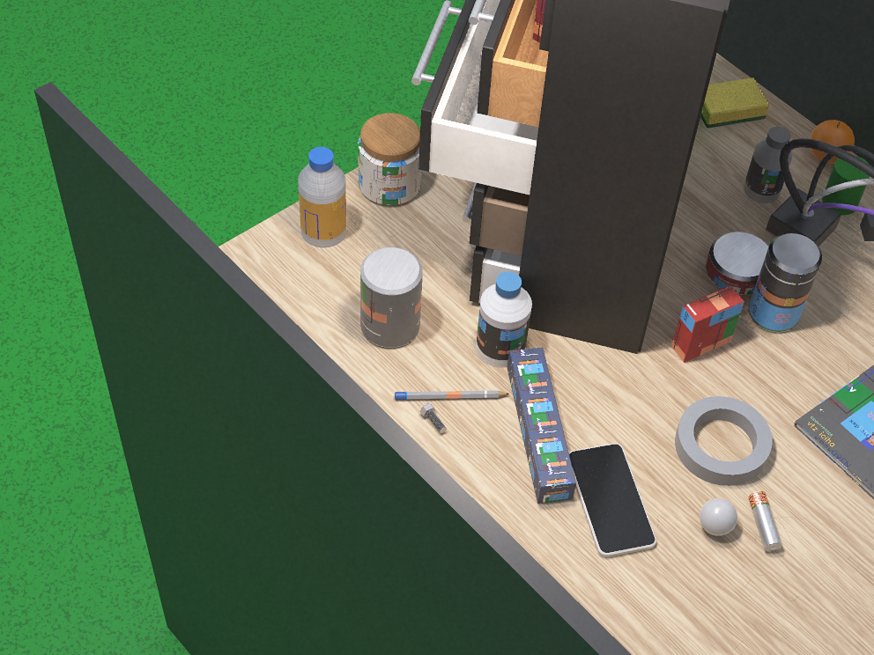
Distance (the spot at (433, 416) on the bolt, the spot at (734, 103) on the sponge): 69 centimeters
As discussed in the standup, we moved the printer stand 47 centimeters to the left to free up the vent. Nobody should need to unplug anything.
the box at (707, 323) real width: 9 centimeters
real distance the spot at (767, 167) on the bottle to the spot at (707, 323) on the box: 29 centimeters
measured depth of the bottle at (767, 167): 191 centimeters
